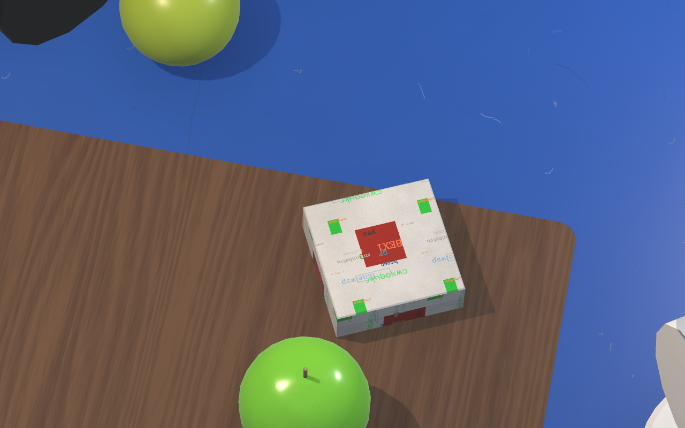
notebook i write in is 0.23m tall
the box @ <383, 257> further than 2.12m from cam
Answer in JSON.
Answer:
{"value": false}
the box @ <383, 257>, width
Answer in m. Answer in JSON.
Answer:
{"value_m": 0.08}
